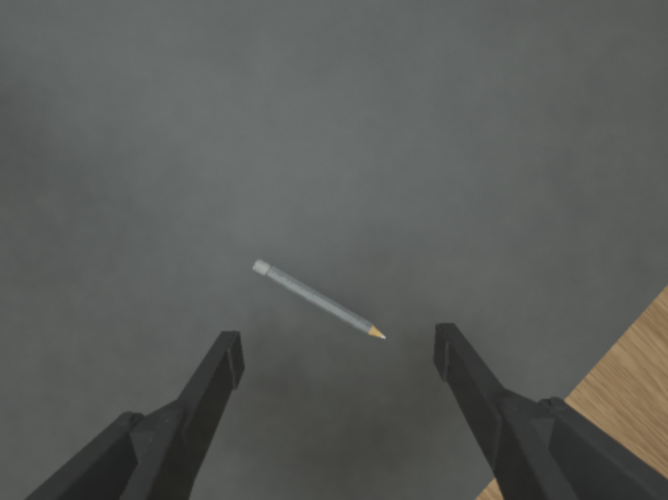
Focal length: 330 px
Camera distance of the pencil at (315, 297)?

The depth is 0.231 metres.

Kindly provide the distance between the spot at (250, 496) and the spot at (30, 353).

Straight line: 0.188 metres.

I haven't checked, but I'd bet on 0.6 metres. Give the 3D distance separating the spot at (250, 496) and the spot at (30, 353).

Around 0.188 metres.

